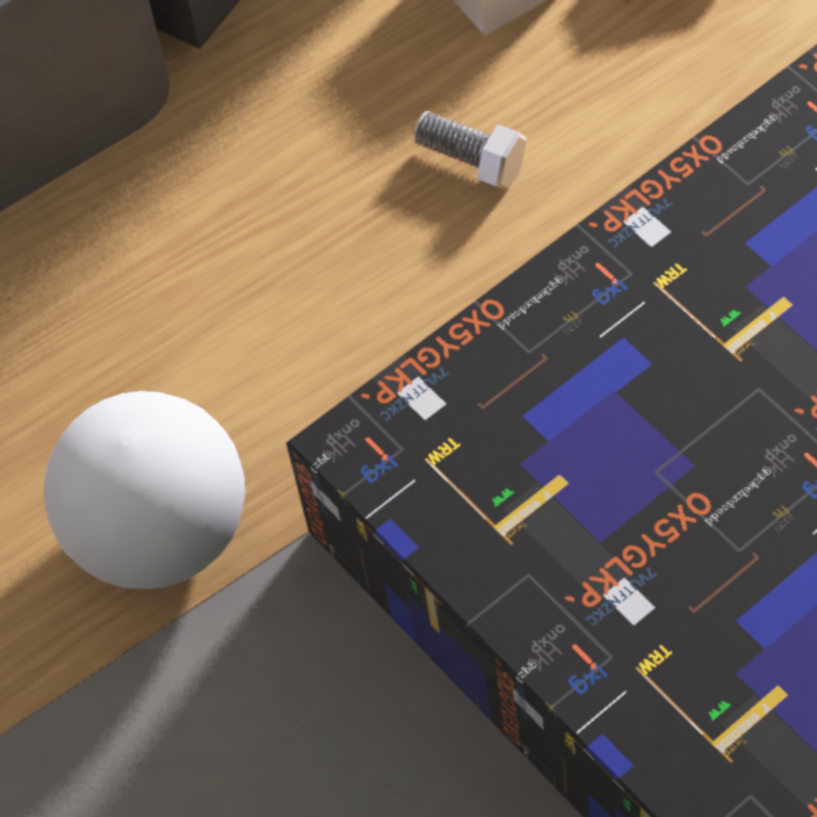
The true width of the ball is 0.055 meters.
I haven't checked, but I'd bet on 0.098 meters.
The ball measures 0.055 meters across.
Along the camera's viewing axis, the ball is 0.687 meters out.
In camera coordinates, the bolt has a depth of 0.795 meters.
